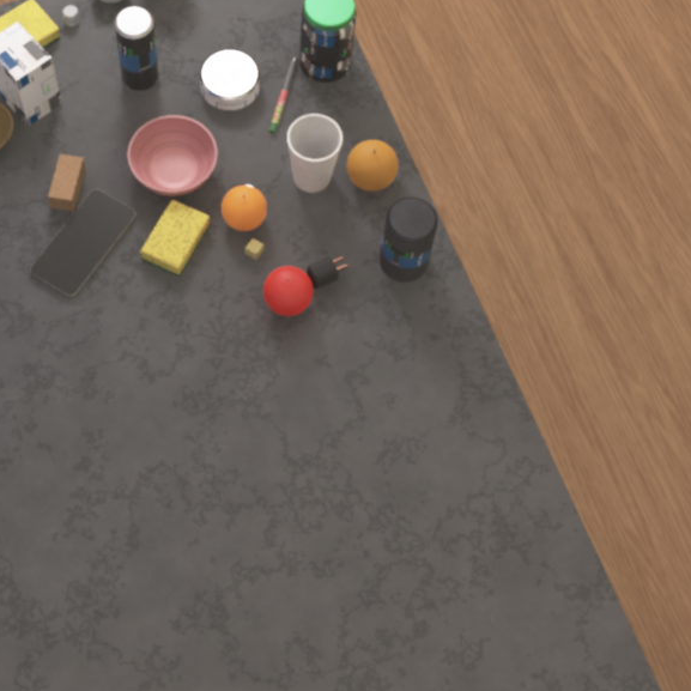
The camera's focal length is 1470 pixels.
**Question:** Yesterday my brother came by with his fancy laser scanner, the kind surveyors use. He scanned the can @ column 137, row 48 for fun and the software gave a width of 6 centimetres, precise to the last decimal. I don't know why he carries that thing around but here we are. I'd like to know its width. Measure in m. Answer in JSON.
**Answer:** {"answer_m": 0.06}

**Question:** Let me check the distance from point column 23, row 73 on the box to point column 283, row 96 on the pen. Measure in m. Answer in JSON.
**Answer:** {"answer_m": 0.44}

